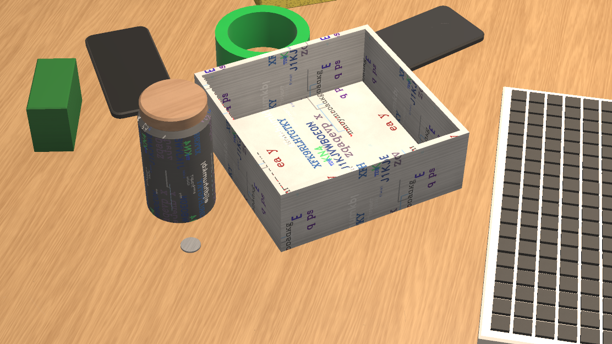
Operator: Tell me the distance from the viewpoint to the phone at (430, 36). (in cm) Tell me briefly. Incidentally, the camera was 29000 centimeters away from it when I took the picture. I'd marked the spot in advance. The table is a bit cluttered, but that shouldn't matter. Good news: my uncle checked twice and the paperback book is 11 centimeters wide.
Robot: 29000 centimeters can't be right. It looks like about 130.9 centimeters.
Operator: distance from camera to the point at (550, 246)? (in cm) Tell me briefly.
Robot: About 104.7 centimeters.
